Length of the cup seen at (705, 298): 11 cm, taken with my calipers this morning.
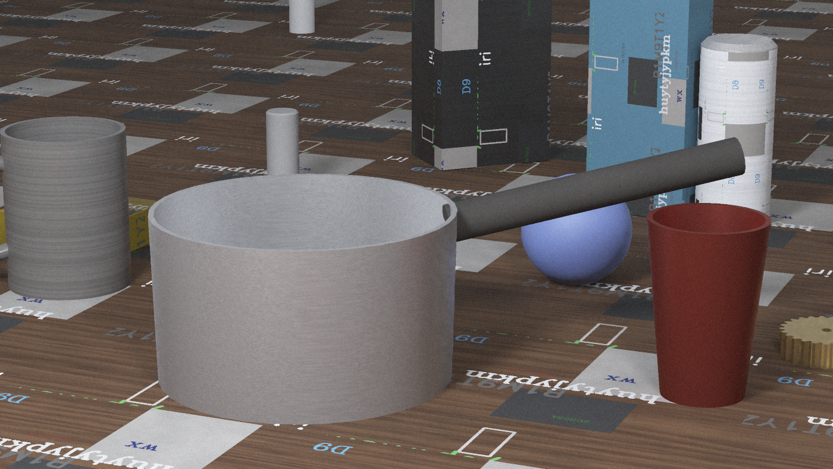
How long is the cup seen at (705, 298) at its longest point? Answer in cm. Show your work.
True size = 11.0 cm (from the question)
So the length is 11.0 cm.
